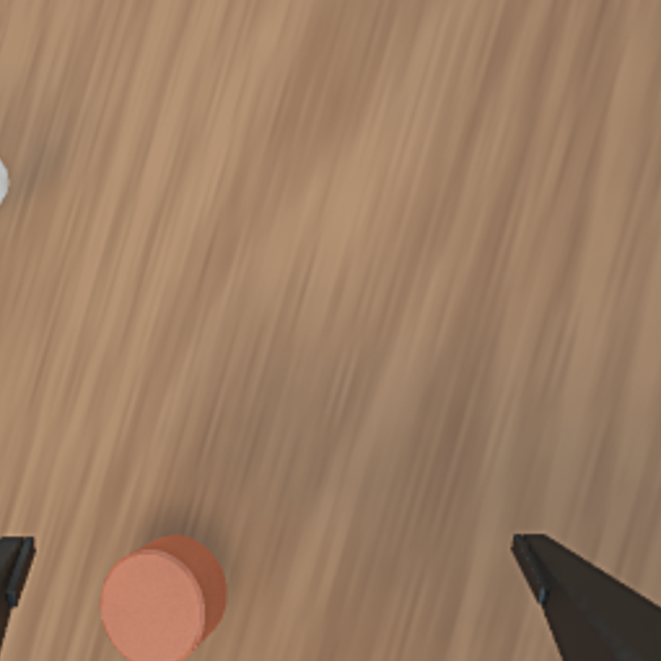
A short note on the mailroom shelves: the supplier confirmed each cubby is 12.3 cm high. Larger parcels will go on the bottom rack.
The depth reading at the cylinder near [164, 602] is 20.2 cm.
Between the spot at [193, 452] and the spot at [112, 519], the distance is 3.6 cm.
